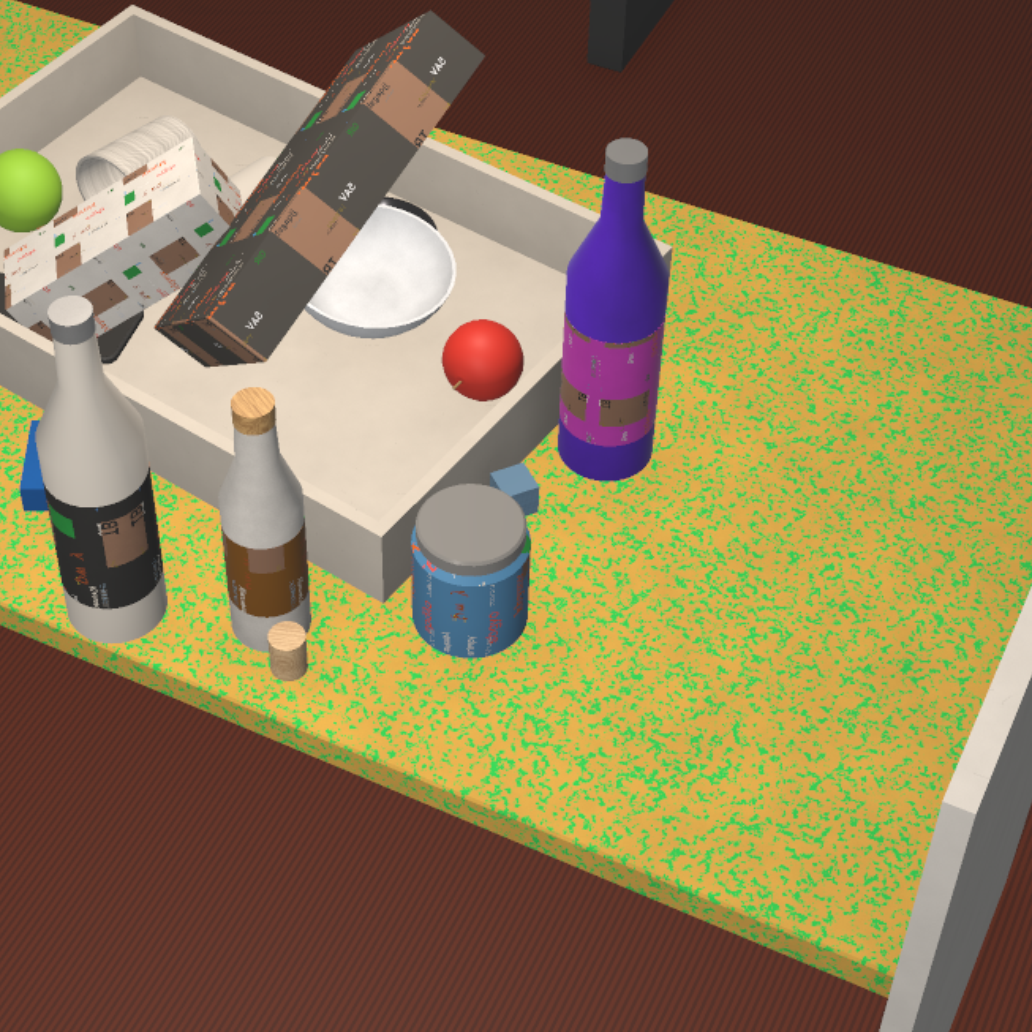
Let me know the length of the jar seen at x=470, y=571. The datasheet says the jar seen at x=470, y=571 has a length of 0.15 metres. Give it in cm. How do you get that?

Physical size = 15.0 cm (your figure)
Answer: 15.0 cm
